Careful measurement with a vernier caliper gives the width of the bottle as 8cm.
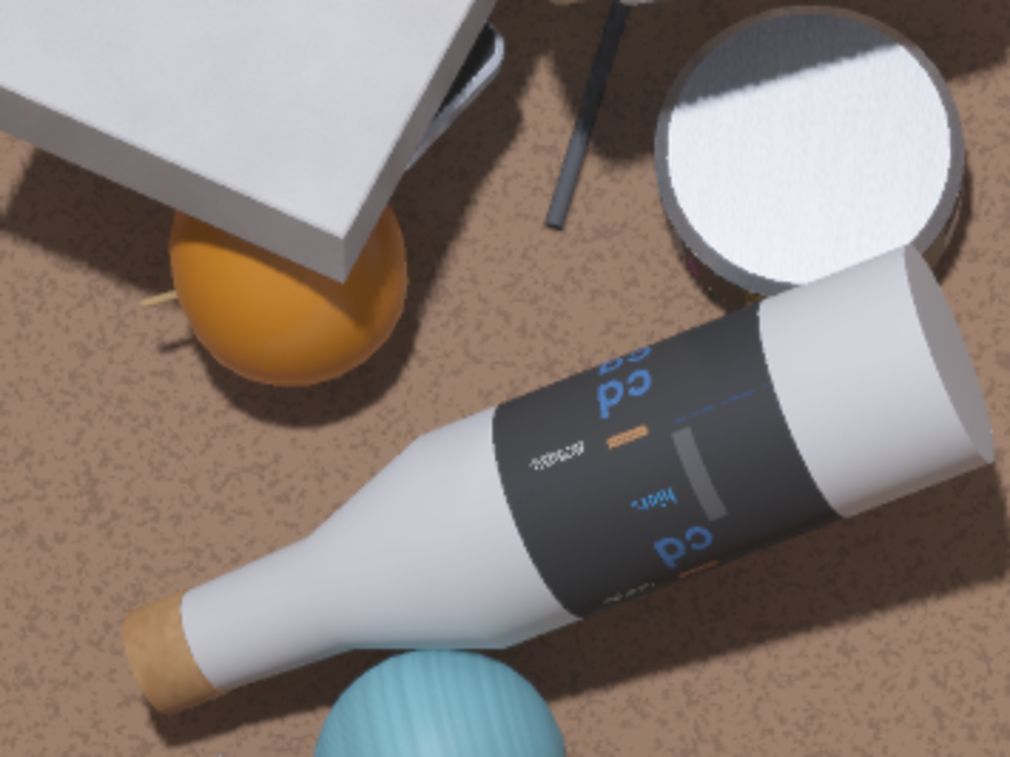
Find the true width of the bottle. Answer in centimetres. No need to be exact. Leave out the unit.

8

